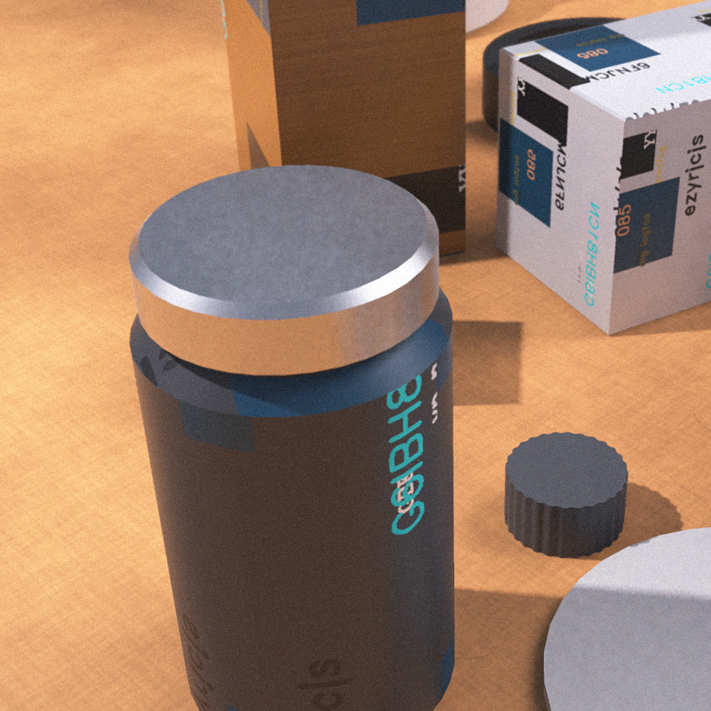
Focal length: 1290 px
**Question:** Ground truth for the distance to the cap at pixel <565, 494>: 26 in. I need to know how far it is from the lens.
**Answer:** The distance from the camera to the cap at pixel <565, 494> is 26 in.

